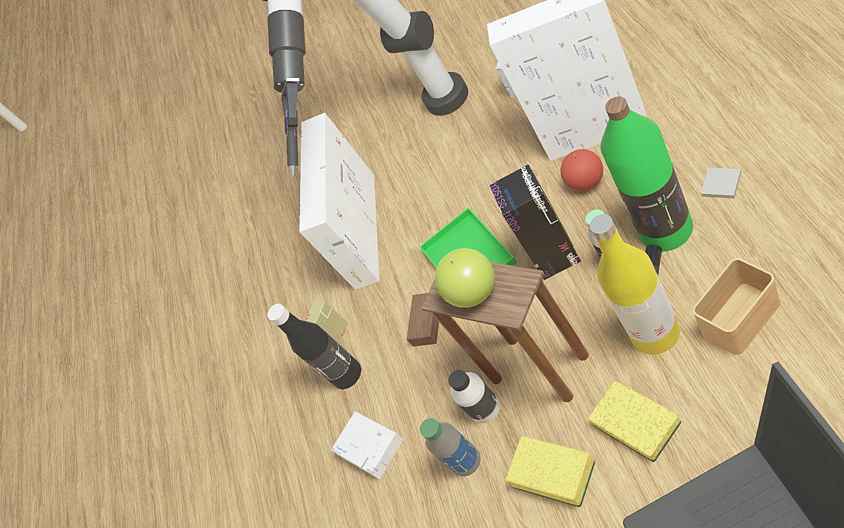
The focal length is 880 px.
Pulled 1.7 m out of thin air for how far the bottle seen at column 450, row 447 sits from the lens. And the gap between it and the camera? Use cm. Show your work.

True size ≈ 4.8 cm
Edge pixels: (438, 458), (460, 434)
Size in the image = sqrt((460 - 438)^2 + (458 - 434)^2) = 33 px
Distance from the camera = focal length * true size / size in the image = 880 * 4.8 / 33 = 128.0 cm
